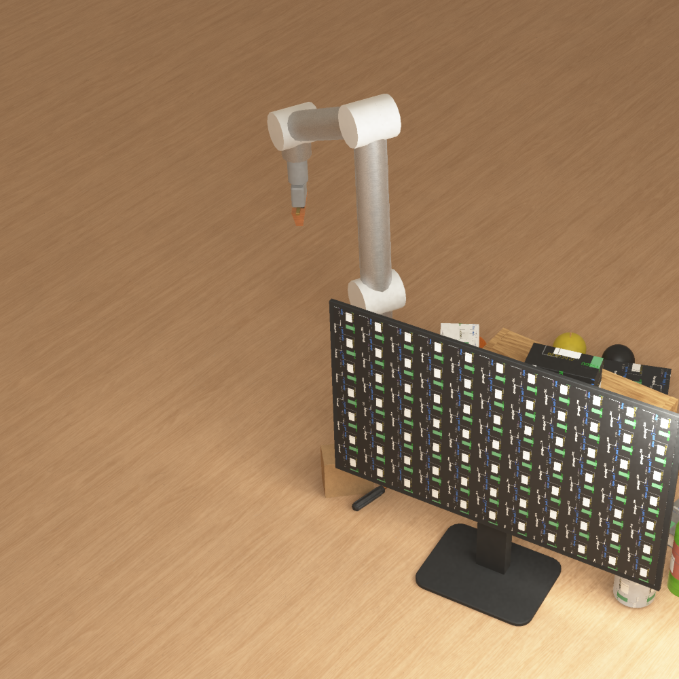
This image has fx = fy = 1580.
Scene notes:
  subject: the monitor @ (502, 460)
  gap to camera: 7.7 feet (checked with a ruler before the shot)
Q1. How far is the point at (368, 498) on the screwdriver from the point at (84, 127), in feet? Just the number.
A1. 4.6

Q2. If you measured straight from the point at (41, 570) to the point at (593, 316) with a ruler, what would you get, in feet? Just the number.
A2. 3.8

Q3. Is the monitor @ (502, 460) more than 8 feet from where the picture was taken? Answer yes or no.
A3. No.

